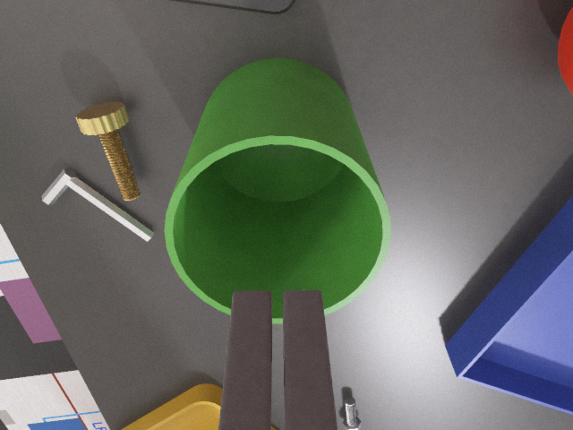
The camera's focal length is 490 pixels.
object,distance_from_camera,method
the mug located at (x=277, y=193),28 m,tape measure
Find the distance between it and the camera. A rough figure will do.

It looks closer to 28 cm, so I'd double-check that 28 m.

